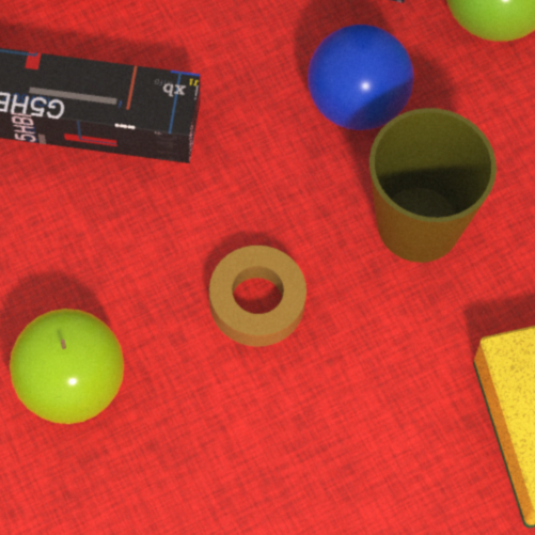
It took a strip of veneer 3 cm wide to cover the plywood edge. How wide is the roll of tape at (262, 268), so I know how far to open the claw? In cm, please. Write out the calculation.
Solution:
Depth: about 124.6 cm
Edge pixels: (209, 295), (304, 295)
Size in pixels = 304 - 209 = 95 px
Focal length: about 2030 px
True size = depth * size in pixels / focal length = 124.6 * 95 / 2030 = 5.8 cm
